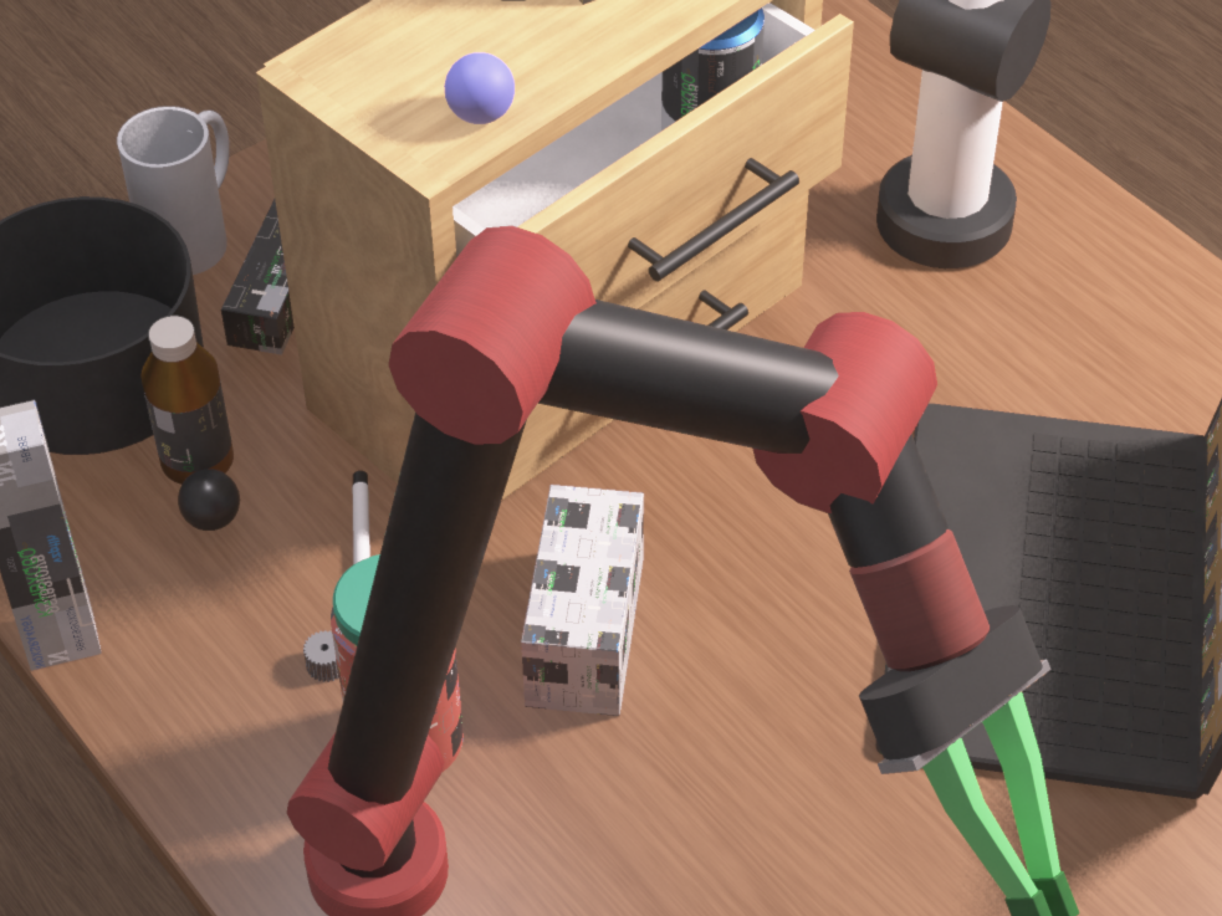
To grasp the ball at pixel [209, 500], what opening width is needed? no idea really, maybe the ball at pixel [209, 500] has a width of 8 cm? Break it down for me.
Distance from the camera ≈ 167.3 cm
Edges: (178, 499), (239, 499)
Apparent span = 239 - 178 = 61 px
Focal length ≈ 2450 px
Real span = distance from the camera * apparent span / focal length = 167.3 * 61 / 2450 = 4.2 cm
